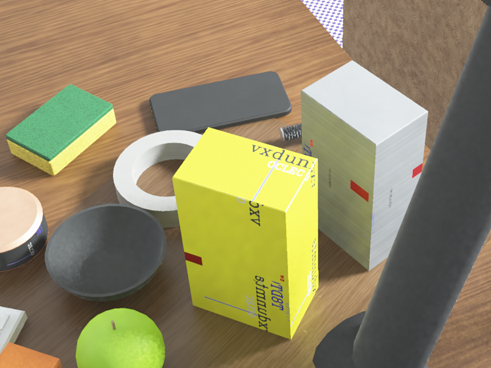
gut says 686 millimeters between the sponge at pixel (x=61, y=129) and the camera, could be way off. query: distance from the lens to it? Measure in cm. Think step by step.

Physical size ≈ 10.3 cm
Opposite edges: (24, 159), (97, 97)
Size in the image = √((97 - 24)² + (159 - 97)²) = 96 px
Focal length ≈ 960 px
Distance from the camera = focal length · physical size / size in the image = 960 · 10.3 / 96 = 103.0 cm
